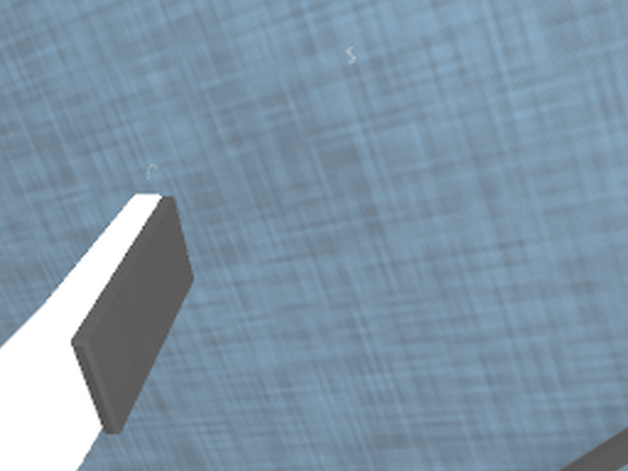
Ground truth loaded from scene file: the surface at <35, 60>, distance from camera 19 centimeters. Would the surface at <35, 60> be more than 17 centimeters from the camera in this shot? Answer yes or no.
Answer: yes
